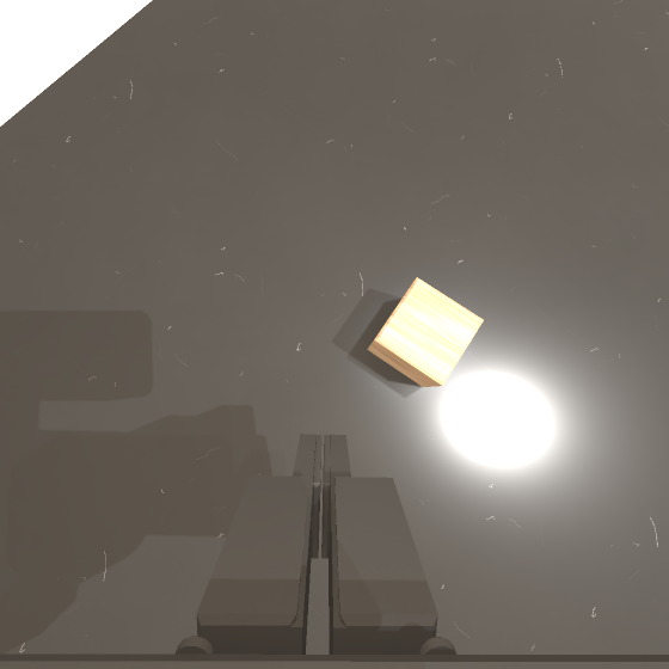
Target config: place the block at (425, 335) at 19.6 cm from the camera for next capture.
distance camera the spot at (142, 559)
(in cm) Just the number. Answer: 18.9
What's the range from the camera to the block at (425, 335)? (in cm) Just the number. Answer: 16.9
